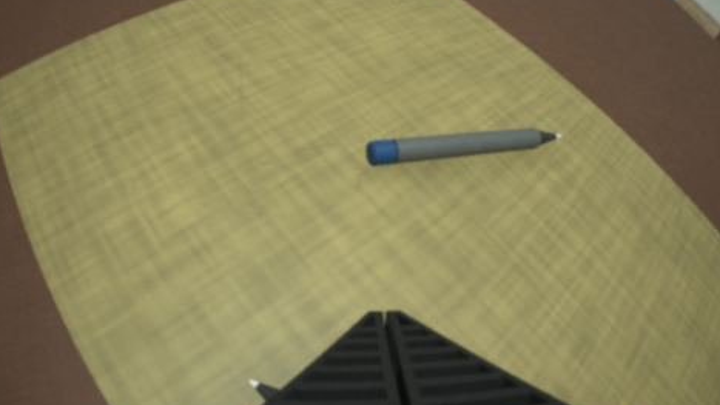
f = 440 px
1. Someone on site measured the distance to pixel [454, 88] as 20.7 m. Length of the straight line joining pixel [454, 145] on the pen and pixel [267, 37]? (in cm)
10.5 centimeters
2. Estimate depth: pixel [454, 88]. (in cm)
It looks closer to 20.7 centimeters, so I'd double-check that 20.7 m.
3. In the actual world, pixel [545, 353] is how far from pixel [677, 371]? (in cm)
7.4 centimeters
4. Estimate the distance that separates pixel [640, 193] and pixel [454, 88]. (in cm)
11.4 centimeters
